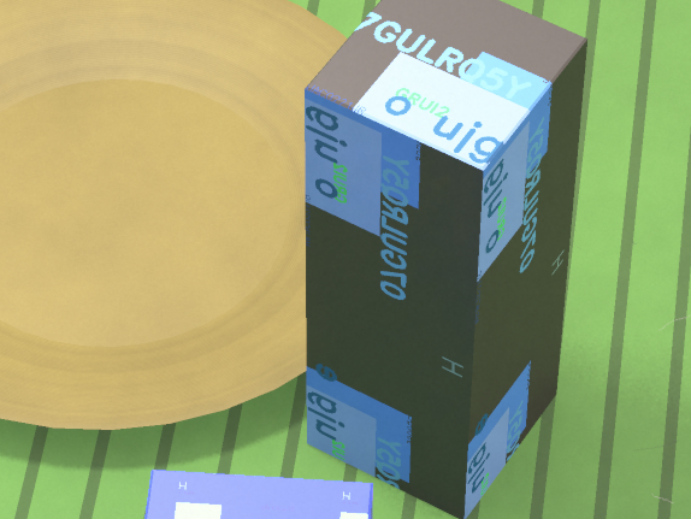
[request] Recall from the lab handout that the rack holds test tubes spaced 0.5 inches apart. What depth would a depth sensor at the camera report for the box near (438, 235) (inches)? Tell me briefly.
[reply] Roughly 44.2 inches from the viewpoint.
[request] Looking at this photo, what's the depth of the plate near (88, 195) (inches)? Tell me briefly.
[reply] Roughly 52.6 inches.
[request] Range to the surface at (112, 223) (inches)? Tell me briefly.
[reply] Depth: 52.2 inches.
